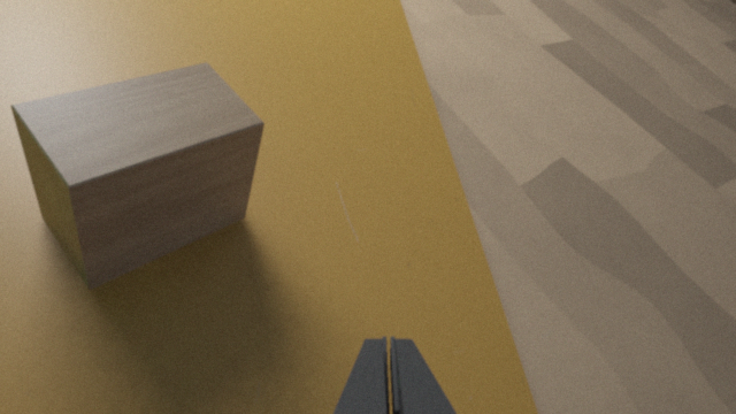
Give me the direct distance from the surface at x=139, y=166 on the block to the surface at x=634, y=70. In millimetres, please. 441 mm
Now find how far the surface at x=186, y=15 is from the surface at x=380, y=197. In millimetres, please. 158 mm
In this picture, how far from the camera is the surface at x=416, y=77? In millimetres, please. 315 mm
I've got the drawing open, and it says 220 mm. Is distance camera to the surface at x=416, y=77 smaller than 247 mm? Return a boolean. true
